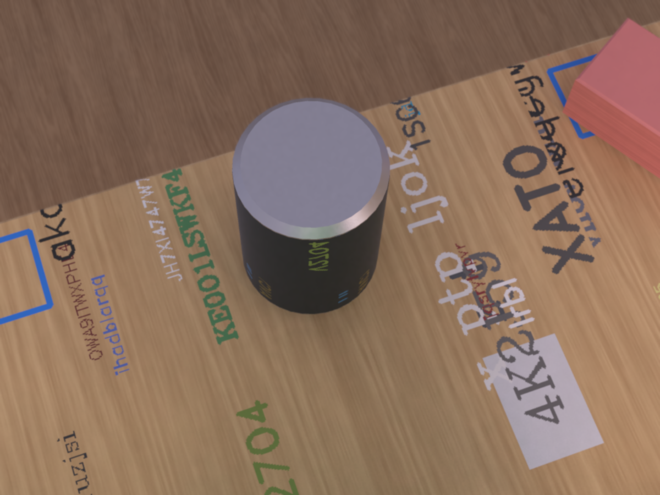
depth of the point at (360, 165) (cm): 56
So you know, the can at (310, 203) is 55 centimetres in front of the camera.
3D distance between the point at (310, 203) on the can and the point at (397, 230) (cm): 13
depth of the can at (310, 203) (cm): 55
